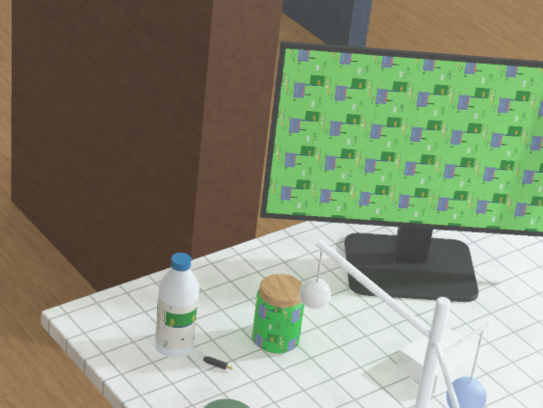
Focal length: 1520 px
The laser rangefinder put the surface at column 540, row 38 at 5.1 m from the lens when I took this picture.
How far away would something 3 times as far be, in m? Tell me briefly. Going by the figure you gave, it's 15.3 m.
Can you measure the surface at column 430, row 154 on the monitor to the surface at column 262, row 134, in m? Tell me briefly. I get 0.9 m.
